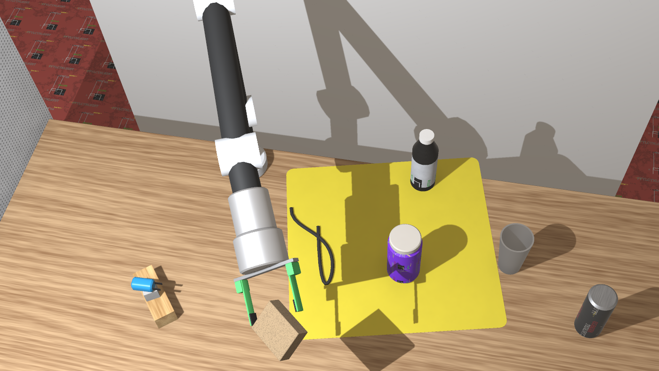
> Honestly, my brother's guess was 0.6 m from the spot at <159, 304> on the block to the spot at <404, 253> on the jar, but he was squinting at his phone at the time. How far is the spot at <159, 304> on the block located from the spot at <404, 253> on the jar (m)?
0.5
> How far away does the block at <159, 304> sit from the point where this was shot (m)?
1.6
